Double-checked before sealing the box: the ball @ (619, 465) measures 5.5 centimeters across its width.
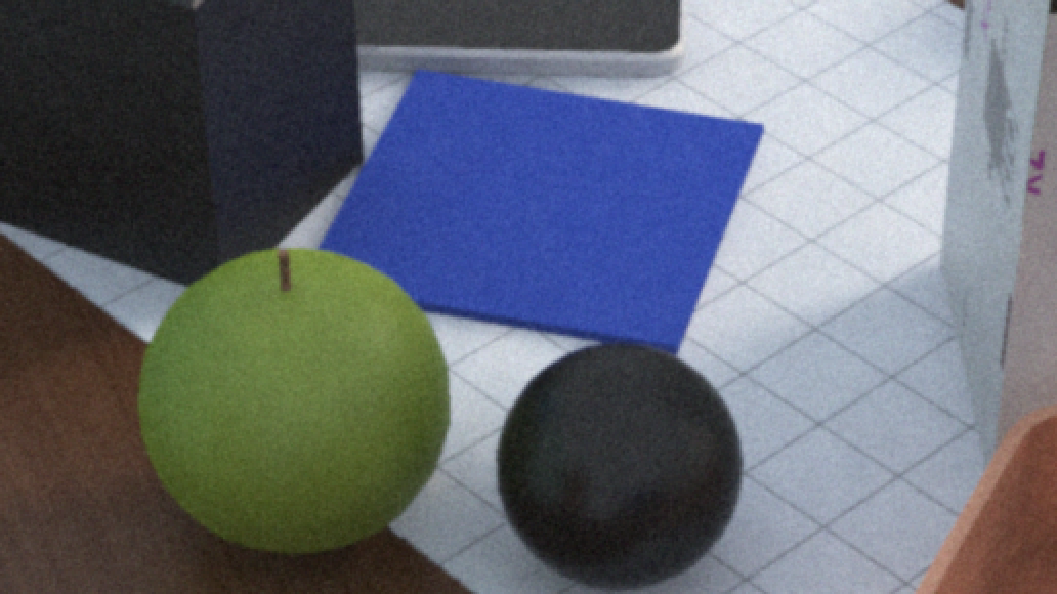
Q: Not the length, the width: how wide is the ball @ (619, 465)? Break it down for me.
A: Physical span = 5.5 cm (as stated)
So the width is 5.5 cm.
